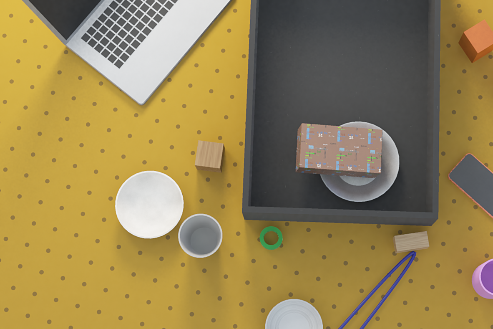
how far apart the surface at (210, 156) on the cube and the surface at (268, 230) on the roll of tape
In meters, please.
0.2

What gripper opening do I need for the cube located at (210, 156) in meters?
0.06

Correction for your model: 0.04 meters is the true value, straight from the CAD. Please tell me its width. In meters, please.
0.04

